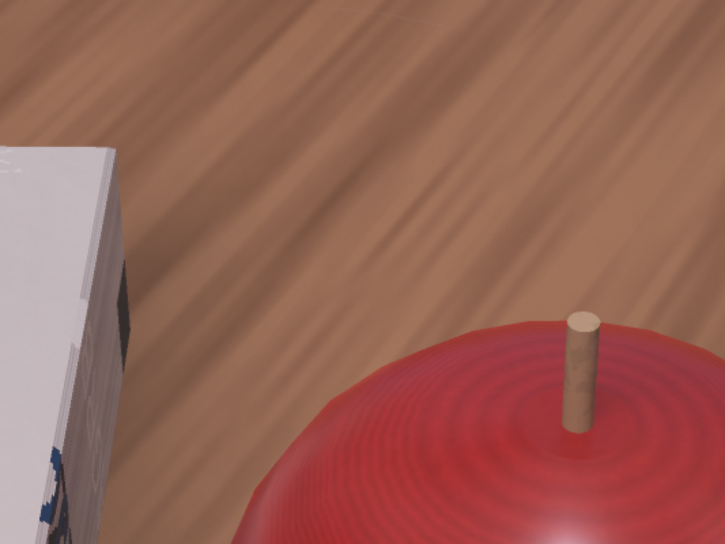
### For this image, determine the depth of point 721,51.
34.6 cm

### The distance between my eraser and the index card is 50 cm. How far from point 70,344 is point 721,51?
12.5 cm

